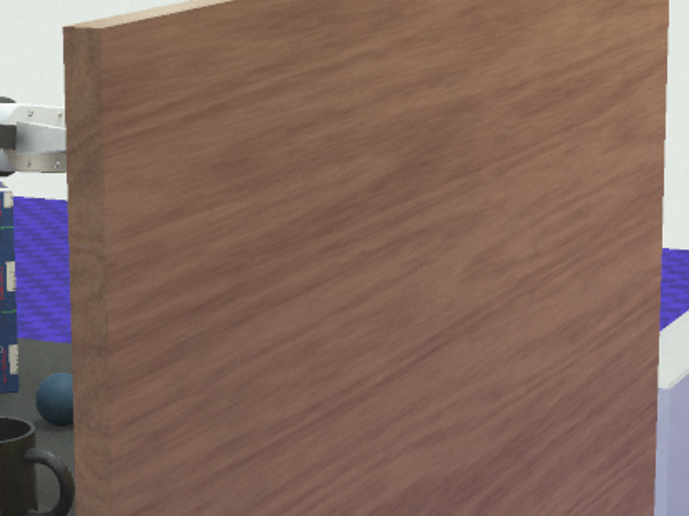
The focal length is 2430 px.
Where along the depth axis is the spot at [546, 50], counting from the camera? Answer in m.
around 1.684 m
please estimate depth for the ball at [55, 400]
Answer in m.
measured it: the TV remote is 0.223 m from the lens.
around 1.928 m
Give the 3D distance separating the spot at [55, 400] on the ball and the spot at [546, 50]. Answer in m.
around 0.512 m
